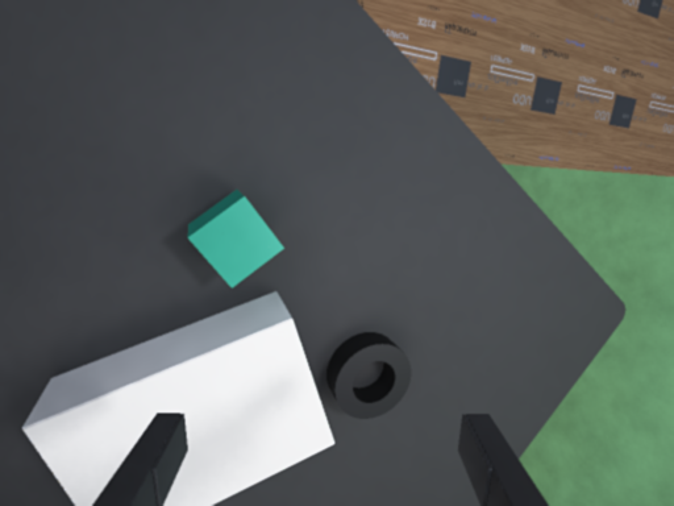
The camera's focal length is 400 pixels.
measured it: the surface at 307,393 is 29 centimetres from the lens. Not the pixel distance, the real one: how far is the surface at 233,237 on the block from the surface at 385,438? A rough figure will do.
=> approximately 27 centimetres
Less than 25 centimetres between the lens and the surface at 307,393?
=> no
